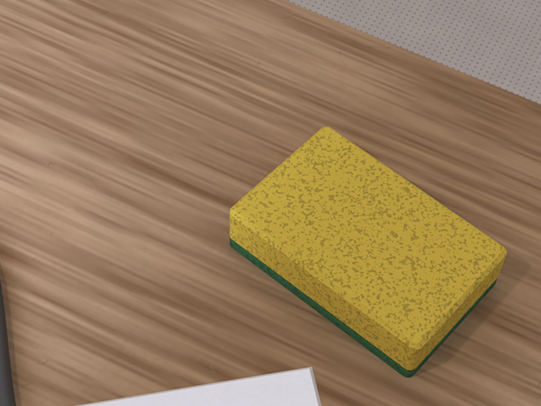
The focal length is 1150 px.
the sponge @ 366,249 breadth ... 7.4 centimeters
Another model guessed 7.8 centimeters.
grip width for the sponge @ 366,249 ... 7.4 centimeters
